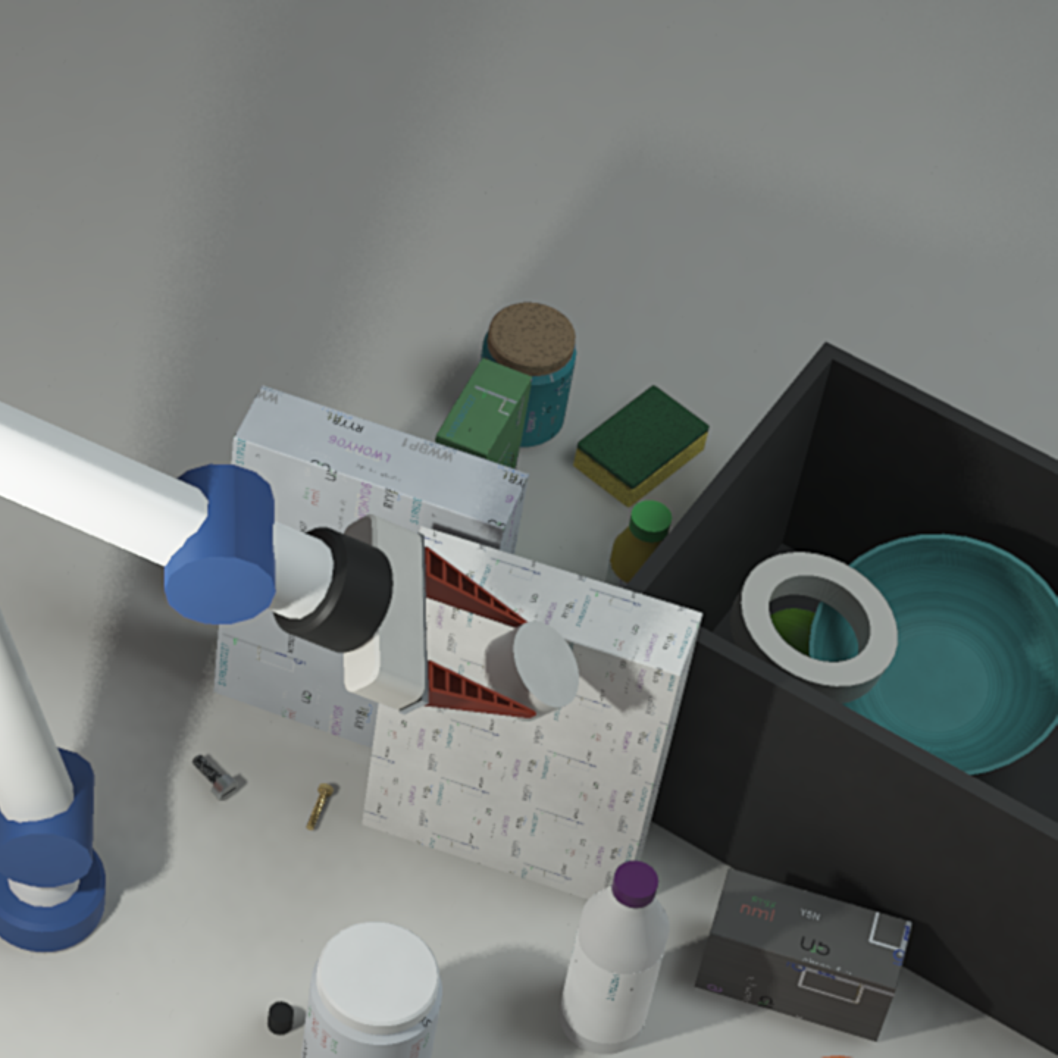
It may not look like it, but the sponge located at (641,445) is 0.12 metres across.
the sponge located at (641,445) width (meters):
0.12
